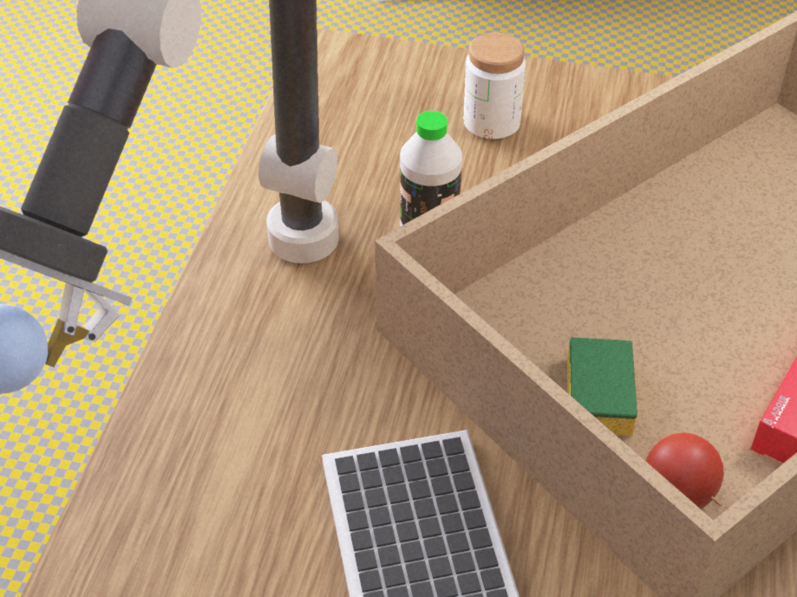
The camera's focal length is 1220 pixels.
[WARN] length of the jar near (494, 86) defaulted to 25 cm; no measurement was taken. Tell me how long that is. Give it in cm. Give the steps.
Depth: about 136.0 cm
Edges: (492, 139), (497, 33)
Apparent size = sqrt((497 - 492)^2 + (139 - 33)^2) = 106 px
Actual size = depth * apparent size / focal length = 136.0 * 106 / 1220 = 11.8 cm
